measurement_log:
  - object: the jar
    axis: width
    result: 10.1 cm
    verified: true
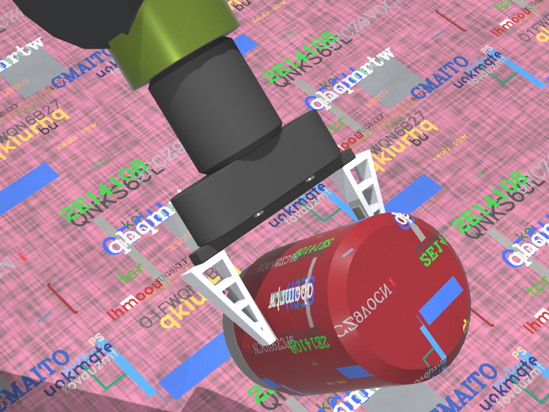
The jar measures 10.1 cm across.
